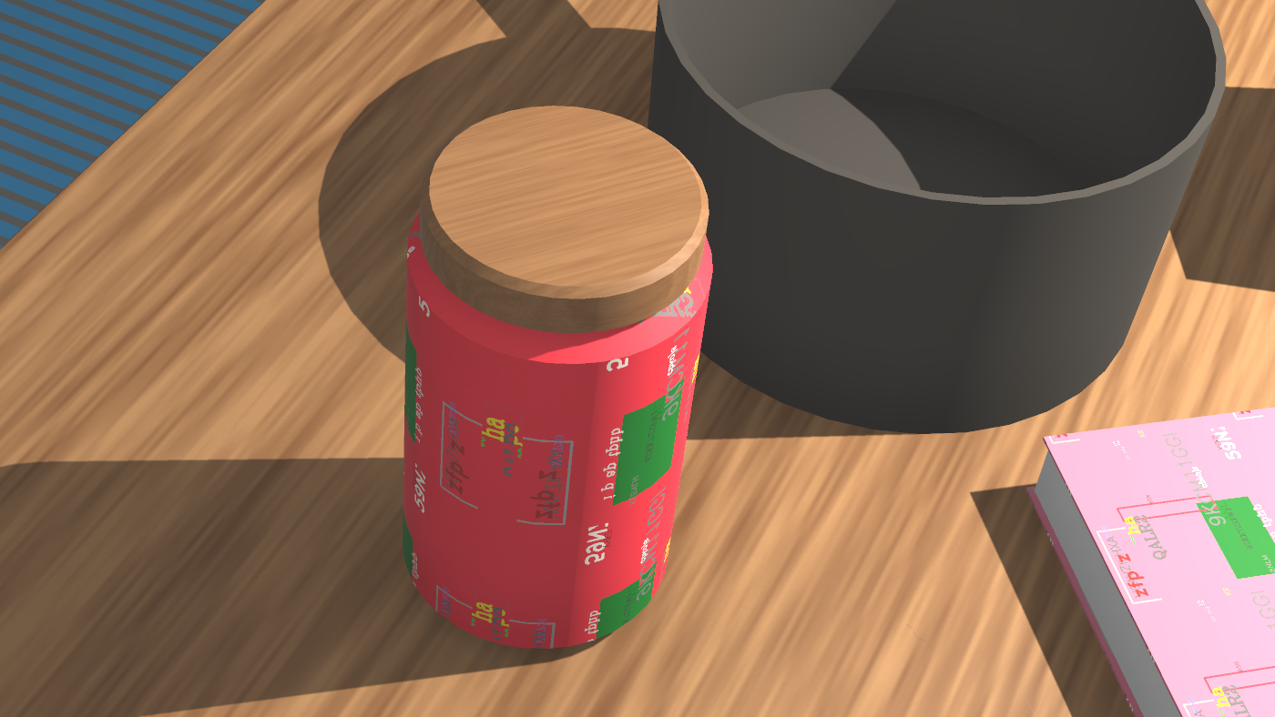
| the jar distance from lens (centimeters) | 48.9 |
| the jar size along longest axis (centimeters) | 14.6 |
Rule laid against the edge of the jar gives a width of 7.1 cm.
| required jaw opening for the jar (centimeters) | 7.1 |
